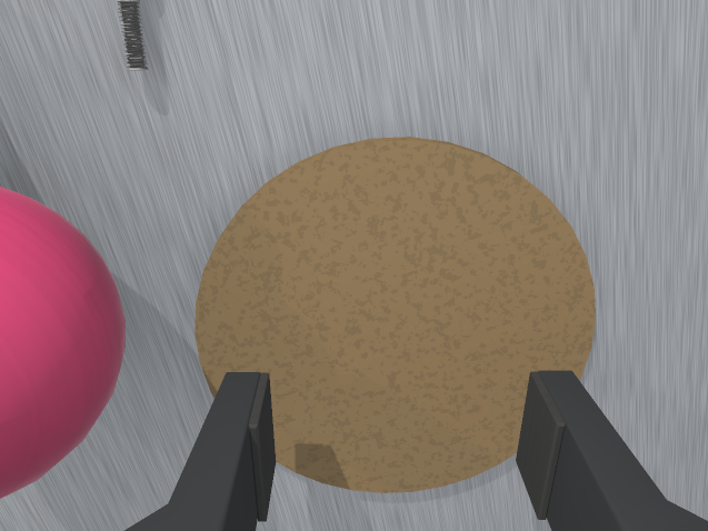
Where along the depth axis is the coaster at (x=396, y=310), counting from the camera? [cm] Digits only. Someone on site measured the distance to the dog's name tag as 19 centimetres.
12.1
